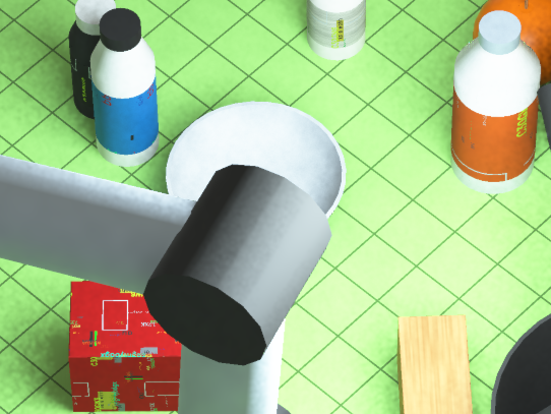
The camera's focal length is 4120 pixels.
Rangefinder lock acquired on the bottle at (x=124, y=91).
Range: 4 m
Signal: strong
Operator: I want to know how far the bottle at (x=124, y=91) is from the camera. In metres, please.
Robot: 4
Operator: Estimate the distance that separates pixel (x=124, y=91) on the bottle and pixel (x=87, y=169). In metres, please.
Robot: 0.13
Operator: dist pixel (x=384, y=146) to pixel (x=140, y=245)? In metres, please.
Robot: 0.82
